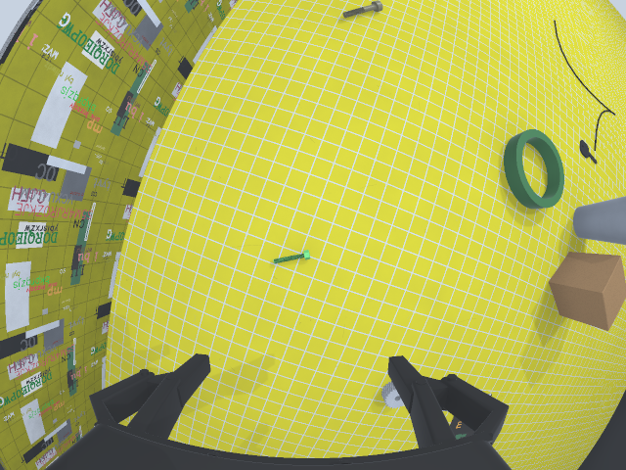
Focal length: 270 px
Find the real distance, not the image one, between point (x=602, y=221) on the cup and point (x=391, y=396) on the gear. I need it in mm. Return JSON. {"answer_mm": 344}
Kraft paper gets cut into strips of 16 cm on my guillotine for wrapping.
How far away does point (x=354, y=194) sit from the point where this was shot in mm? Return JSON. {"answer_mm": 255}
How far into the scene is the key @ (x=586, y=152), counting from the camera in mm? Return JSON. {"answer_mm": 258}
